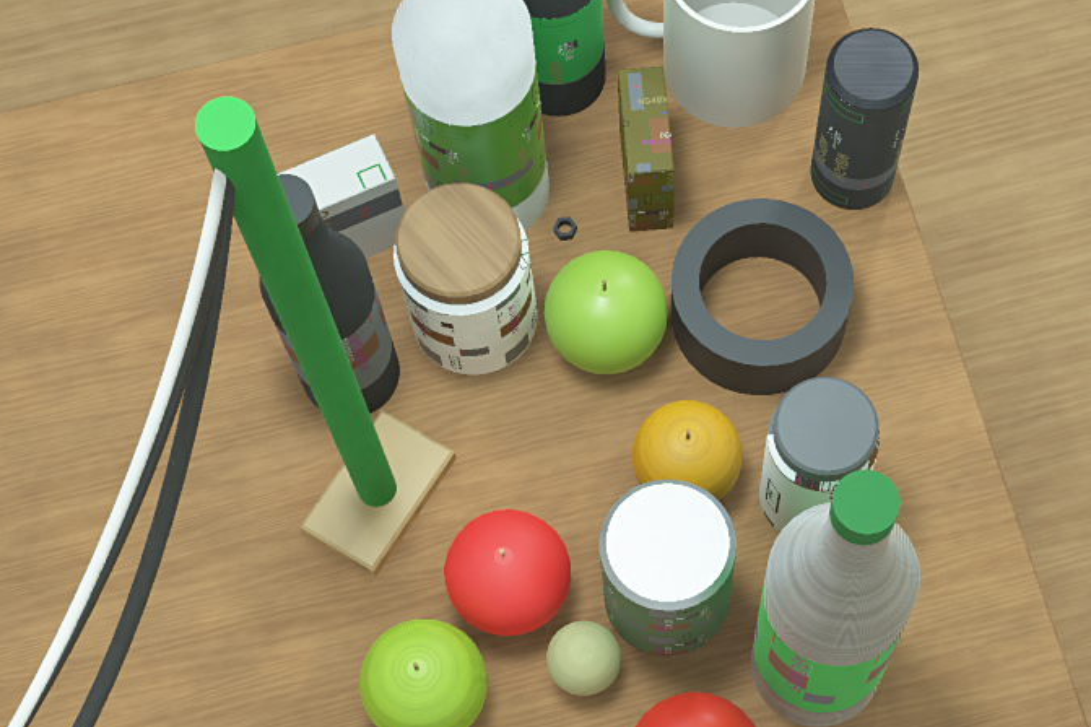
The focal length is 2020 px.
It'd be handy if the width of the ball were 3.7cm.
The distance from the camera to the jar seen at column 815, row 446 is 108.7cm.
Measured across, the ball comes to 4.1cm.
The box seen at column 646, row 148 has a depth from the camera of 119.3cm.
